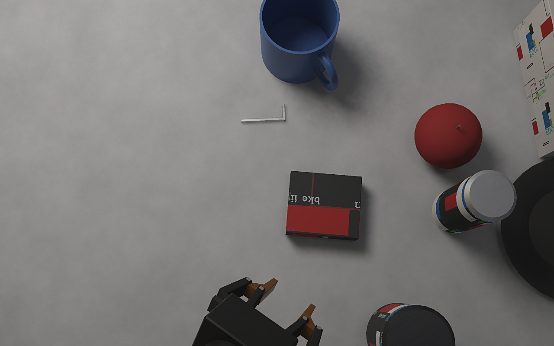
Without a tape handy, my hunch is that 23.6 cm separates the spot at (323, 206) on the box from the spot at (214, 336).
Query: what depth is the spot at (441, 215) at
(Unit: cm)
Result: About 68.8 cm.
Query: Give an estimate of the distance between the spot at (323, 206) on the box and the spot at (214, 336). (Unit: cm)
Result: About 27 cm.
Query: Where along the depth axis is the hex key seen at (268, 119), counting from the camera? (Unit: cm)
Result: About 74.6 cm.
